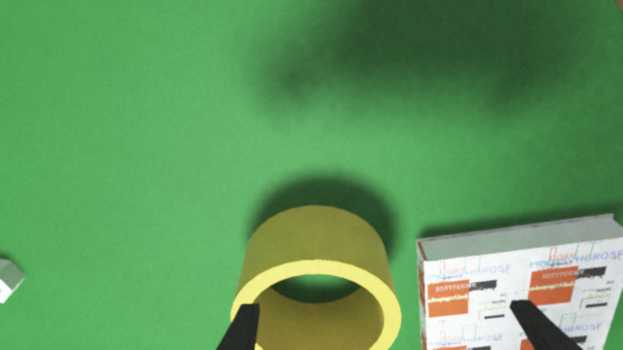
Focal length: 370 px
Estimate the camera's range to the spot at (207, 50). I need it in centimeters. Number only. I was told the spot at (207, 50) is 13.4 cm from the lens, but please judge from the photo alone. 18
